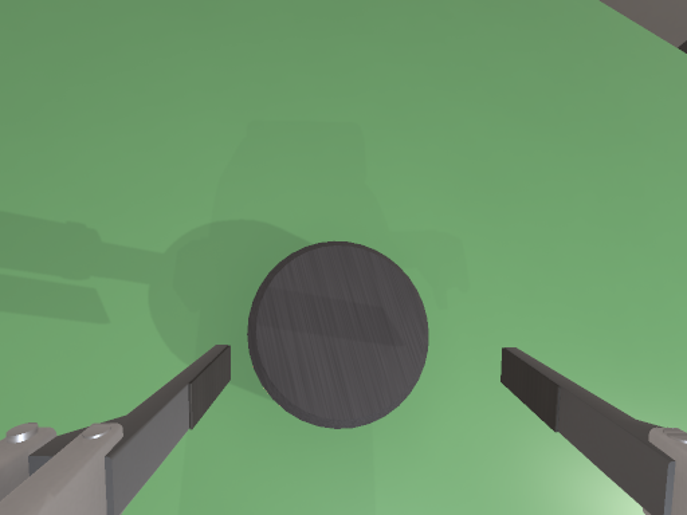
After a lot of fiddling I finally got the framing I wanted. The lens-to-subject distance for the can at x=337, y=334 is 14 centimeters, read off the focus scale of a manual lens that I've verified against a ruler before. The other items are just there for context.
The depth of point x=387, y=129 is 23 centimeters.
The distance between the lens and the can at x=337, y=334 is 14 centimeters.
